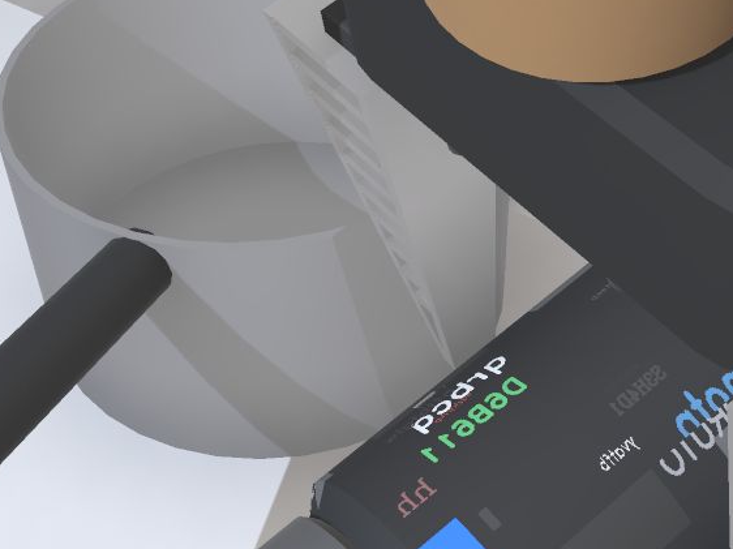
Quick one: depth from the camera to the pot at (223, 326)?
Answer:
18.4 in
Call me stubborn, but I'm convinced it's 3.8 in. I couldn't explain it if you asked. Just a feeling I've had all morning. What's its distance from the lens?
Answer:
18.4 in
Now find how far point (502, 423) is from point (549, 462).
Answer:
0.5 in
